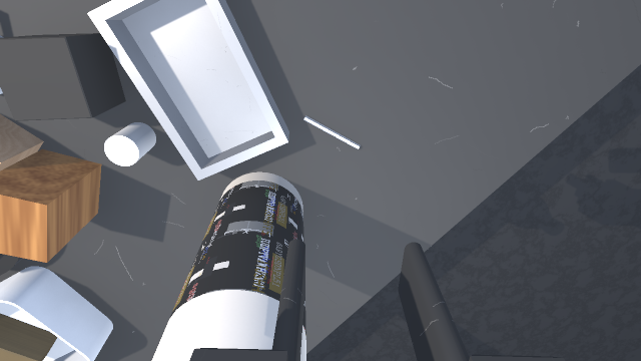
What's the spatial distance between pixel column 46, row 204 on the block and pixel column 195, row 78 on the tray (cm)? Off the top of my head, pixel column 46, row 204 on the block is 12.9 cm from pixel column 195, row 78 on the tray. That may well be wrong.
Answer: Approx. 11.7 cm.
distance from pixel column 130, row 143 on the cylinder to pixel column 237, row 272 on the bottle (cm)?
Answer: Approx. 12.1 cm.
